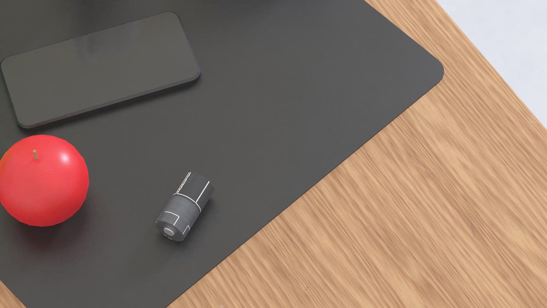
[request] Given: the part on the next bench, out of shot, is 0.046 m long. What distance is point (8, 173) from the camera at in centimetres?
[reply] 115 cm
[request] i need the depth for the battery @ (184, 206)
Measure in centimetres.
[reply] 117.3 cm
